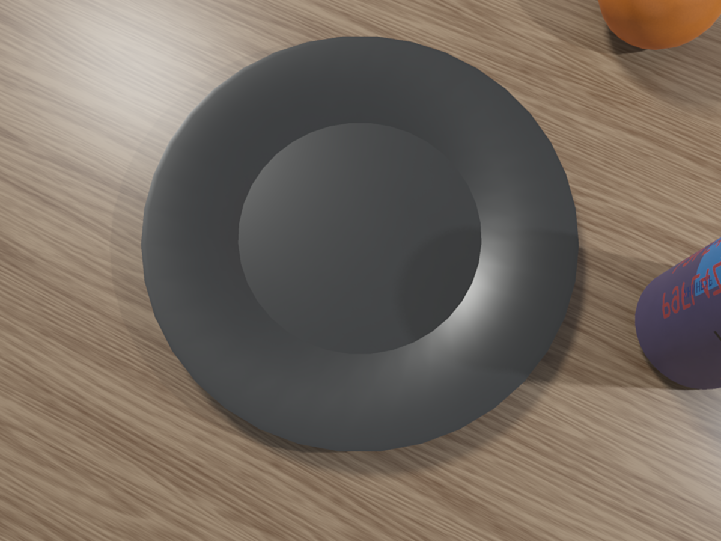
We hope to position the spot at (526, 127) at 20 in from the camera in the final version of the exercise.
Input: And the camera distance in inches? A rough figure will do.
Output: 15
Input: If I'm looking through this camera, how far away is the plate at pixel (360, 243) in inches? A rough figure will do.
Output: 15
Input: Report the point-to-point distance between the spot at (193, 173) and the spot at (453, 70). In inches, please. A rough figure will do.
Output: 6
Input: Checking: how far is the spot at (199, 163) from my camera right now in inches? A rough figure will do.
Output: 15
